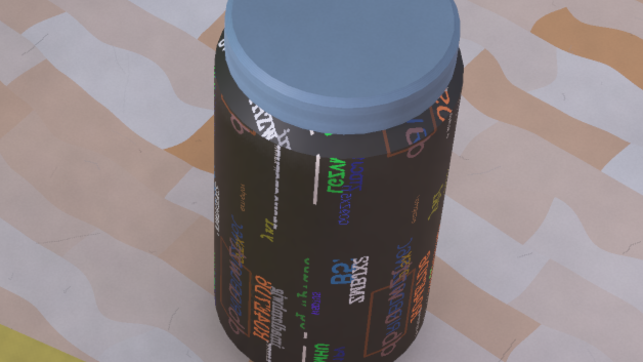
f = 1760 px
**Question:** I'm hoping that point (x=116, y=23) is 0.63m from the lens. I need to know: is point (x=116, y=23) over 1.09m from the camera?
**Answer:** Nope

